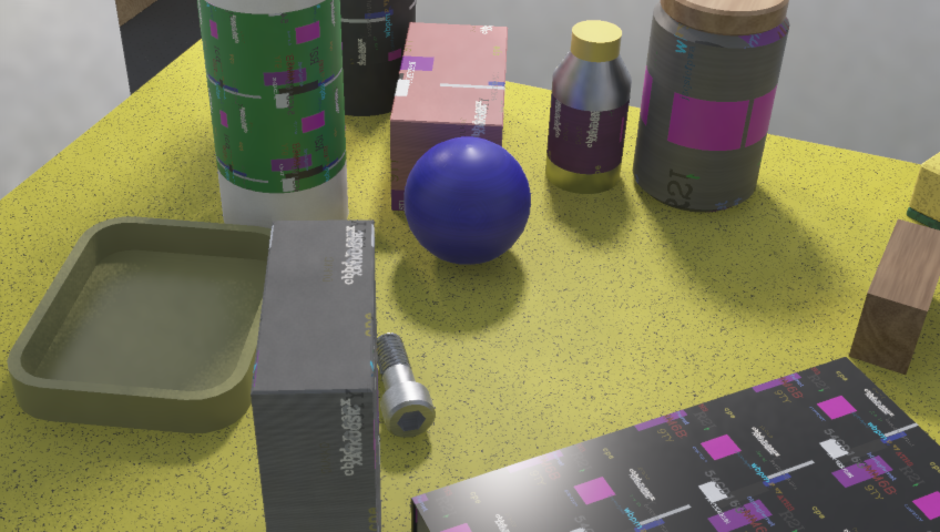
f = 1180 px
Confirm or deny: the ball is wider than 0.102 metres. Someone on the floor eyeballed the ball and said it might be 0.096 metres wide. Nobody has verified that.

No.

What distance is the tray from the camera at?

Approx. 0.63 metres.

